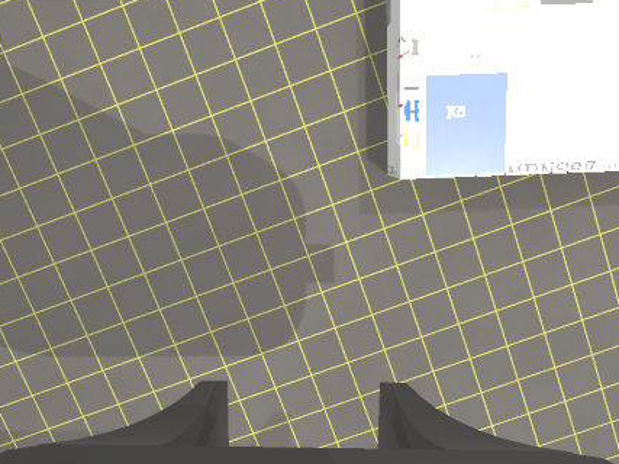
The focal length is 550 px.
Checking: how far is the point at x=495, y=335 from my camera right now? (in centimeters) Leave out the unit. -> 18.8
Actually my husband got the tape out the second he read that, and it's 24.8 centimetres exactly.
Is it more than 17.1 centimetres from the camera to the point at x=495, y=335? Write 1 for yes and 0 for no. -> 1
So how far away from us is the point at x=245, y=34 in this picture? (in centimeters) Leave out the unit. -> 22.4
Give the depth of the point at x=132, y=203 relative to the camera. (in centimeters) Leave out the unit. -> 23.3
